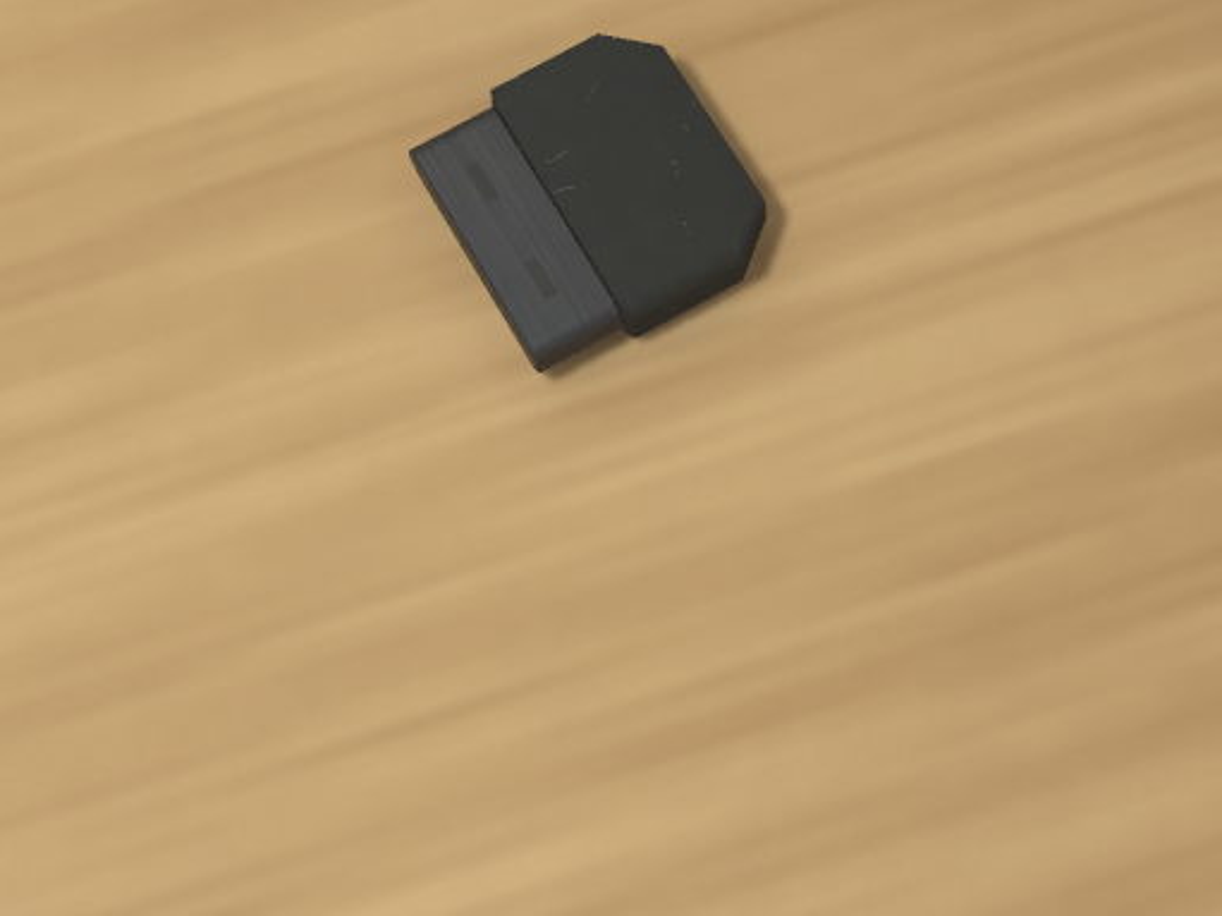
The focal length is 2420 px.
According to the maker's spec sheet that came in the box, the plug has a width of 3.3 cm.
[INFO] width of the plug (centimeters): 3.3
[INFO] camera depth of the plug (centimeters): 28.4
